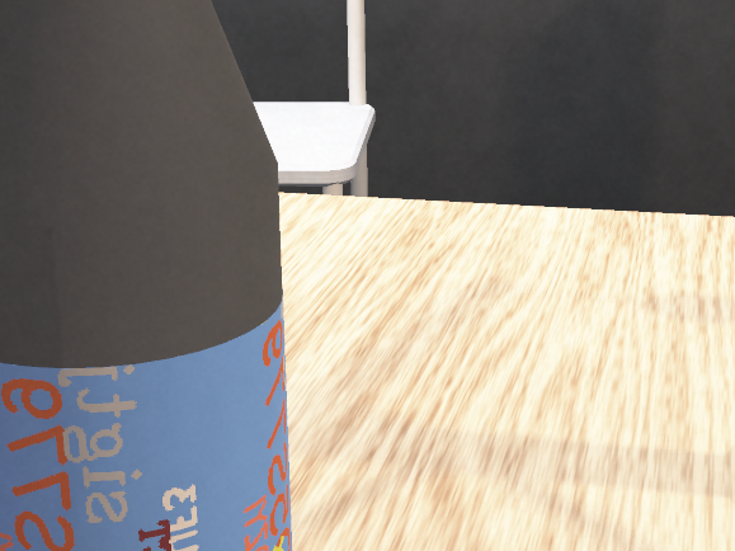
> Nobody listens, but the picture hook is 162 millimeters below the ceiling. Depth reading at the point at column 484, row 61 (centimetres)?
289.4 cm
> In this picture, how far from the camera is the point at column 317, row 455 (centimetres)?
43.2 cm
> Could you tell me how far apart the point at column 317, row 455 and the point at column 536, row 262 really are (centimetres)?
20.6 cm
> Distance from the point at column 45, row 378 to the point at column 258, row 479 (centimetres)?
4.2 cm
